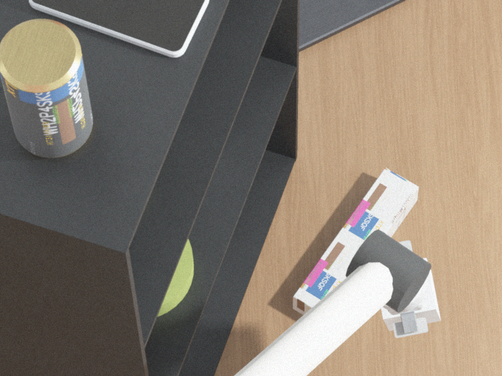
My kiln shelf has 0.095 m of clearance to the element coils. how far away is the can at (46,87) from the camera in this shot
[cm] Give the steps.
Real size ≈ 6.4 cm
Opposite edges: (5, 95), (86, 81)
Apparent size = √((86 - 5)² + (95 - 81)²) = 82 px
Focal length ≈ 2160 px
Depth = focal length × real size / apparent size = 2160 × 6.4 / 82 = 168.6 cm
